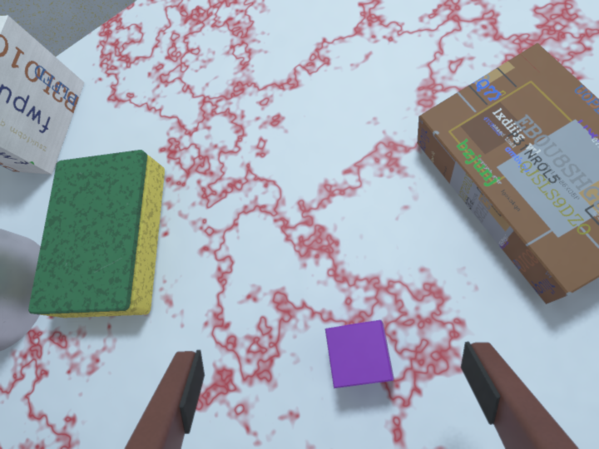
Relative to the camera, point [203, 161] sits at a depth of 283 millimeters.
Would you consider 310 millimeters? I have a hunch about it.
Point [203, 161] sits 283 millimeters from the camera.
